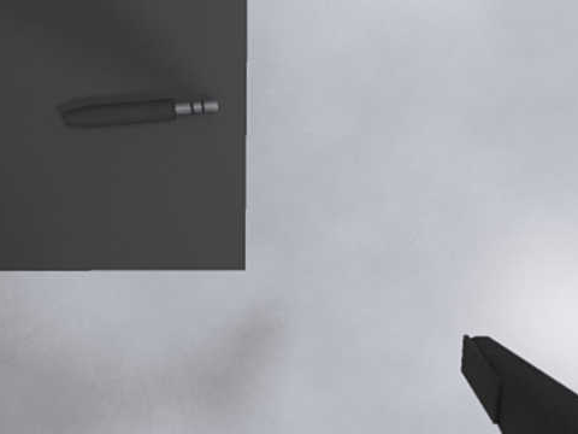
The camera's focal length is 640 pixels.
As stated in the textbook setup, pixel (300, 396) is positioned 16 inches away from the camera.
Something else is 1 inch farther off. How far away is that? 17 inches
